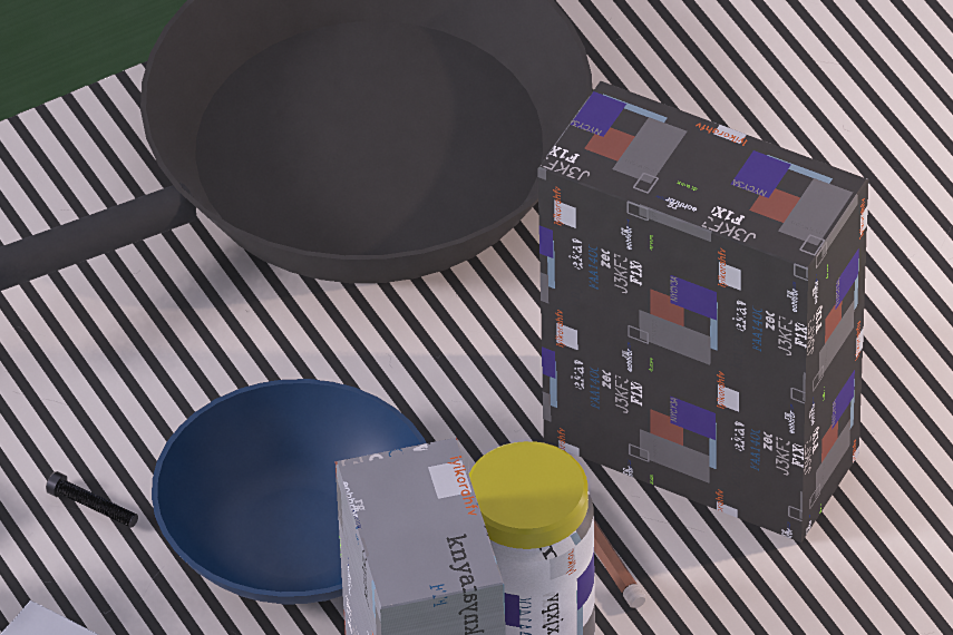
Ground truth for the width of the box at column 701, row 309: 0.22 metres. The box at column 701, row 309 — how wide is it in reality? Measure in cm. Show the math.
Actual span ≈ 22.0 cm (your figure)
No estimate is needed, so the answer is 22.0 cm.
